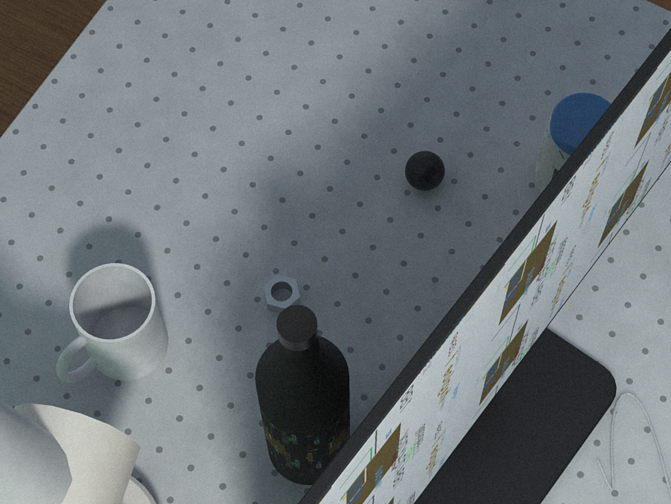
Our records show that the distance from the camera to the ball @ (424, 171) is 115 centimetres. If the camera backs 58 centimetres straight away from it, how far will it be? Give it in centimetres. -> That comes to 173 centimetres.
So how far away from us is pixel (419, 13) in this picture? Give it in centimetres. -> It's 125 centimetres away.
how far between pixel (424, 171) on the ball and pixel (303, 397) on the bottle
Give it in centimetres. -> Straight line: 29.4 centimetres.
